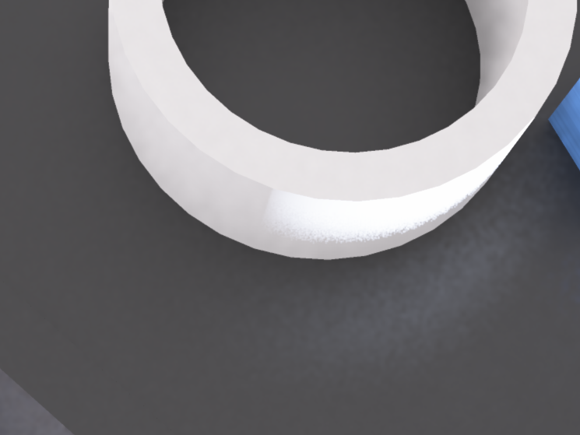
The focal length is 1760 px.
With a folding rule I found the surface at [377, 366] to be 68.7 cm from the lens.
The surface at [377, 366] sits 68.7 cm from the camera.
